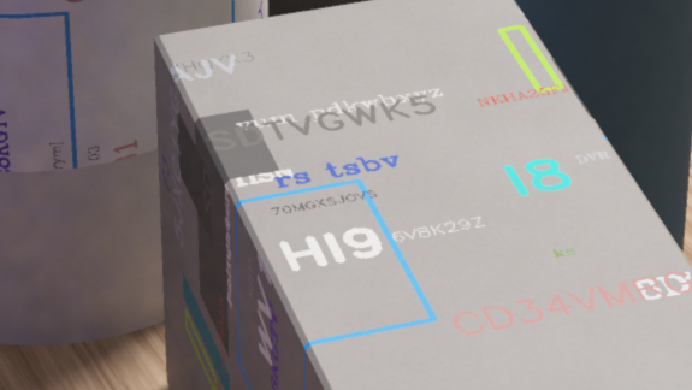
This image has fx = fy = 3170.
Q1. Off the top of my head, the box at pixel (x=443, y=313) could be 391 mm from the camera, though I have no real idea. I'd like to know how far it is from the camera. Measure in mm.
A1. 479 mm

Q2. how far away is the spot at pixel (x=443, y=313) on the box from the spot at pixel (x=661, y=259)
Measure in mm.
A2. 37 mm

